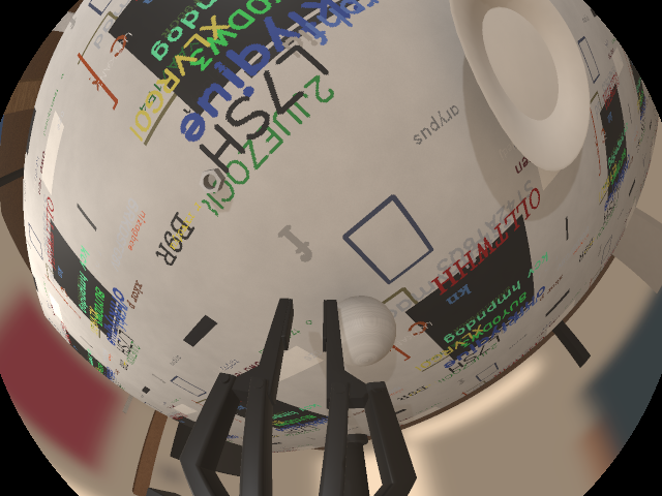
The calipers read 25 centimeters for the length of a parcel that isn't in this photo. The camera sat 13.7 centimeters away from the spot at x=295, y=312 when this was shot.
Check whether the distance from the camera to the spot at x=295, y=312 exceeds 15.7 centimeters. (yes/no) no
